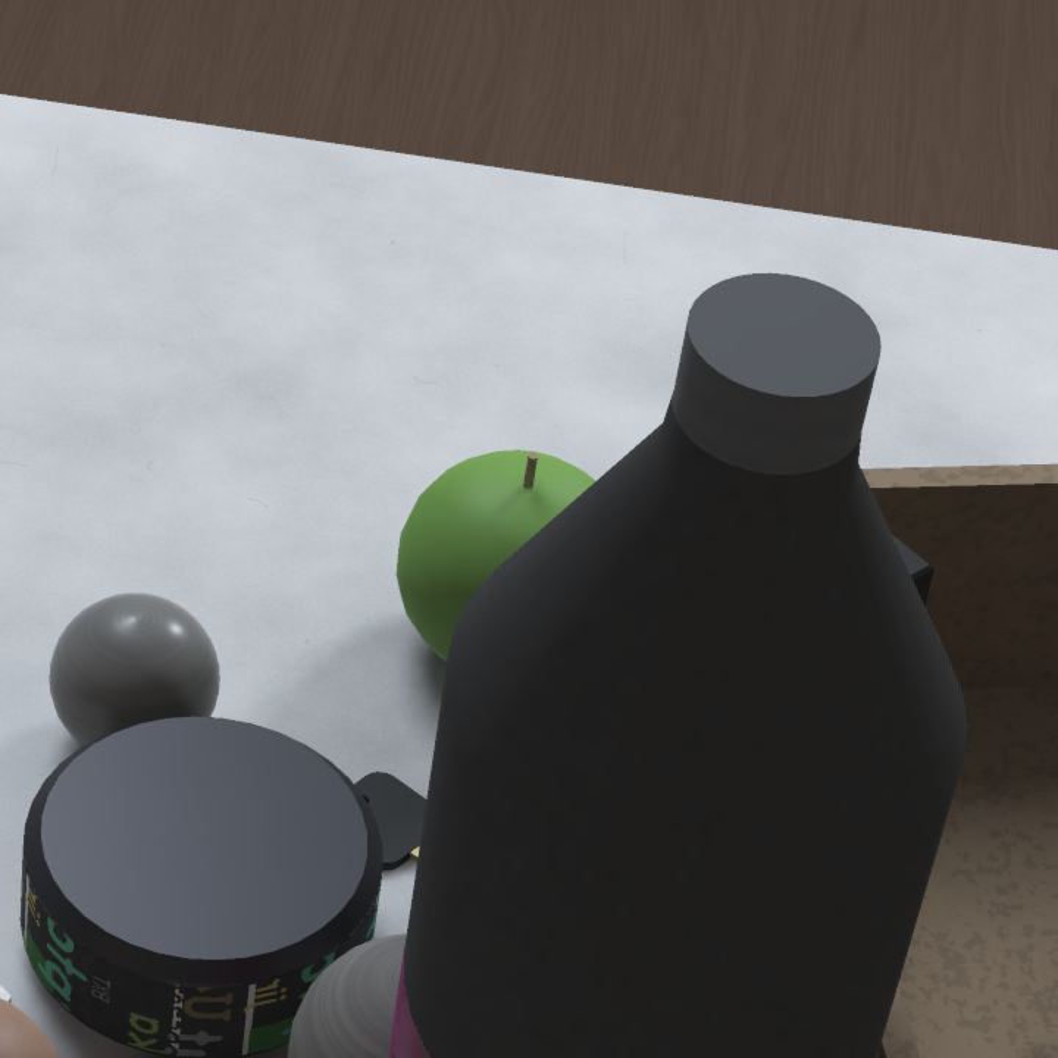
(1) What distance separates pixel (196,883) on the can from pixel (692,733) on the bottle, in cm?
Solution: 27.8 cm.
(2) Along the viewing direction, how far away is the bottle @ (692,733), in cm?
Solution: 57.9 cm.
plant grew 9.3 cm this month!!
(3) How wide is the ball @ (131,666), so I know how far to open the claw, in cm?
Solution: 4.1 cm.
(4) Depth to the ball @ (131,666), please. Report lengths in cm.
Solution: 88.9 cm.
